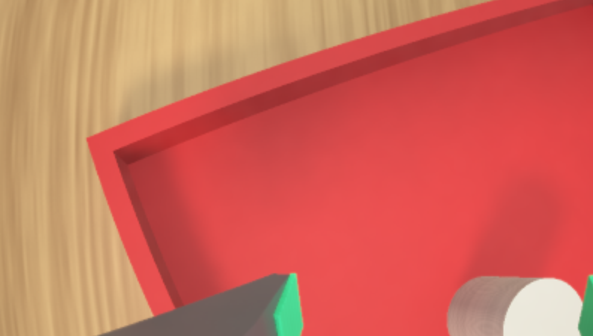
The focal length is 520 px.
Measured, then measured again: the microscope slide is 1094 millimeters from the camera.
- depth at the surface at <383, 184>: 207 millimeters
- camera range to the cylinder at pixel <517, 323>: 157 millimeters
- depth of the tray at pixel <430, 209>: 208 millimeters
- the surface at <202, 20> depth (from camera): 212 millimeters
